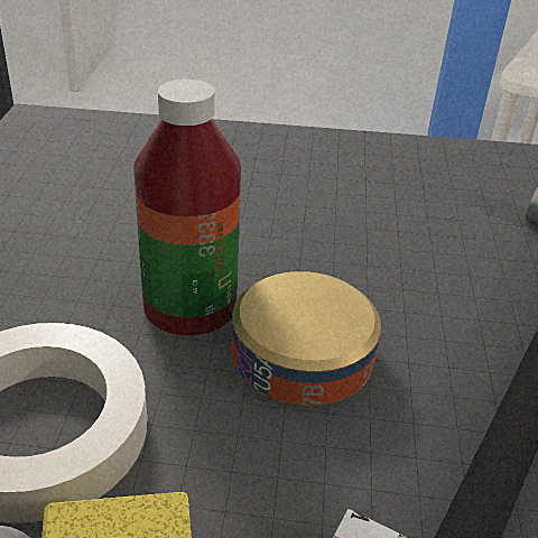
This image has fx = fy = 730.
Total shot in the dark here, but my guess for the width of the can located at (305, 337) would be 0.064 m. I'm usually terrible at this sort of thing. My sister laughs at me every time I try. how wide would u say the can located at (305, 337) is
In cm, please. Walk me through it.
Depth ≈ 40.4 cm
Edge pixels: (232, 336), (378, 340)
Size in the image = sqrt((378 - 232)^2 + (340 - 336)^2) = 146 px
Actual size = depth * size in the image / focal length = 40.4 * 146 / 730 = 8.1 cm
